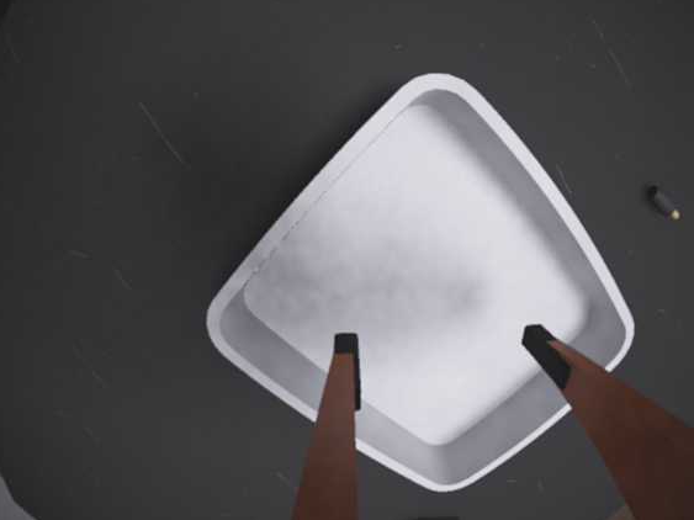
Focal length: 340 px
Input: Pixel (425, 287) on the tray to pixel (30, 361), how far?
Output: Approximately 31.6cm.
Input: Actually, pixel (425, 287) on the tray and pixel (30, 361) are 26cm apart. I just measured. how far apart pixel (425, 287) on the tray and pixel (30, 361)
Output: 26cm.
